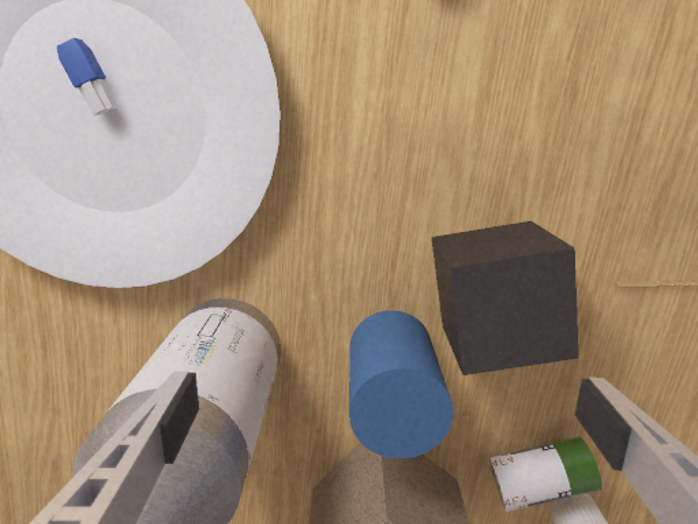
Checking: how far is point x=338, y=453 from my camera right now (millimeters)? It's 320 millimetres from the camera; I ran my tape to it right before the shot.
320
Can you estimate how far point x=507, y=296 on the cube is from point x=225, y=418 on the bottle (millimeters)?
135
